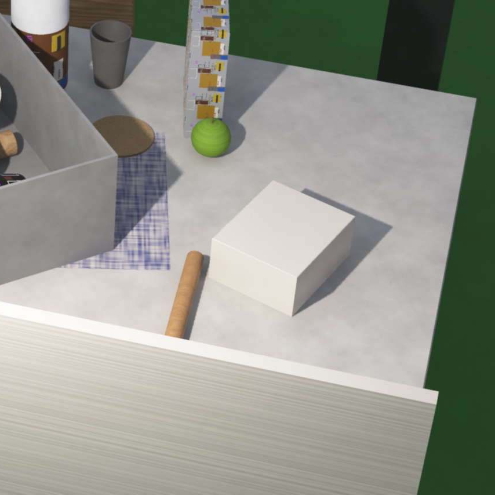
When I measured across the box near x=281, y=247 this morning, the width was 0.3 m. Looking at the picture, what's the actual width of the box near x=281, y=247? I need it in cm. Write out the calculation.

Real size ≈ 30.0 cm (as stated)
No estimate is needed, so the answer is 30.0 cm.
